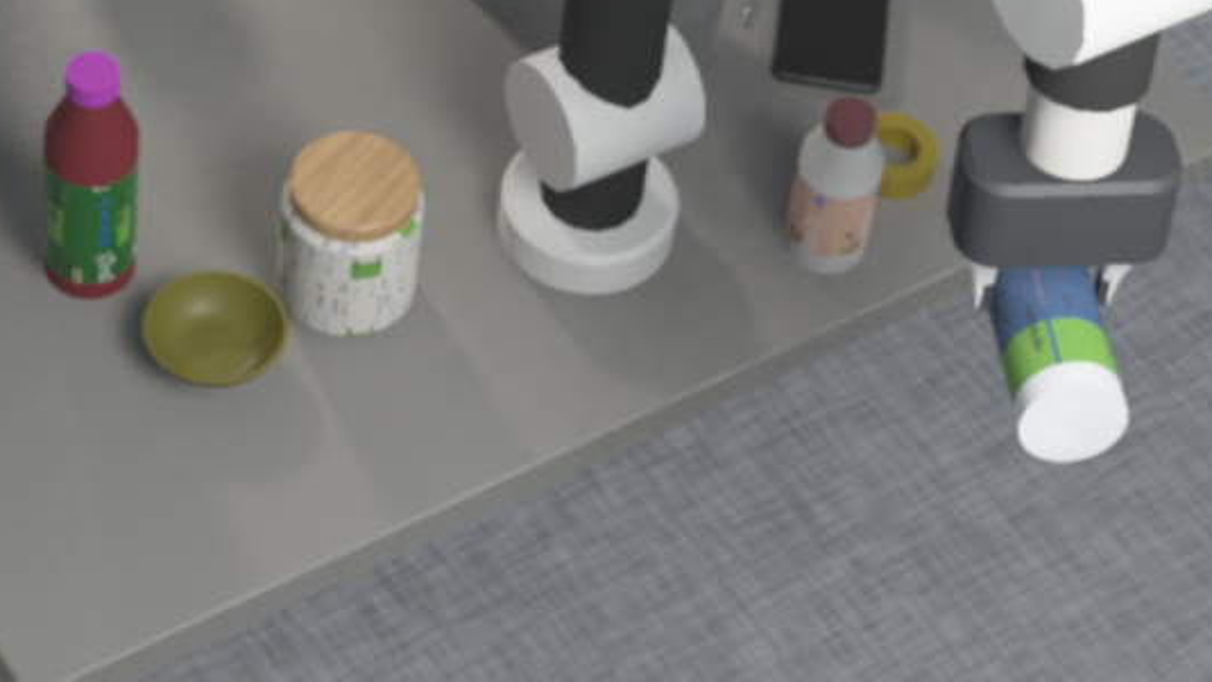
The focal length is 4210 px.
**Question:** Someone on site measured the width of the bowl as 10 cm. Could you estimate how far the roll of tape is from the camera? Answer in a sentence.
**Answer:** The roll of tape sits 316 cm from the camera.

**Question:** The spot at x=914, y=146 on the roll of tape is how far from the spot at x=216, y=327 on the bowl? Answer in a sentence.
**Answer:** Measured point to point, the spot at x=216, y=327 on the bowl and the spot at x=914, y=146 on the roll of tape are 55 cm apart.

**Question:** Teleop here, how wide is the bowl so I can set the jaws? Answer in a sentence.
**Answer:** The bowl measures 10 cm across.

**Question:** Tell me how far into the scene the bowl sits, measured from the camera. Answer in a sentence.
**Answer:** The depth at the bowl is 296 cm.

